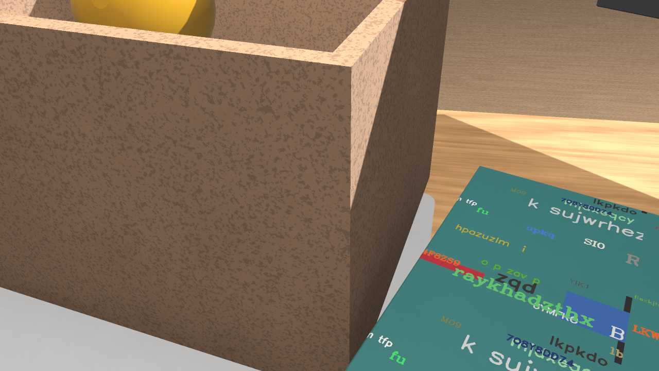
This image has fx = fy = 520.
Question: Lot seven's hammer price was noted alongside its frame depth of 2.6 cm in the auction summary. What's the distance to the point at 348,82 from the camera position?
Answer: Roughly 15.5 cm.

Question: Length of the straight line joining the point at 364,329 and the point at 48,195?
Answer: Roughly 16.4 cm.

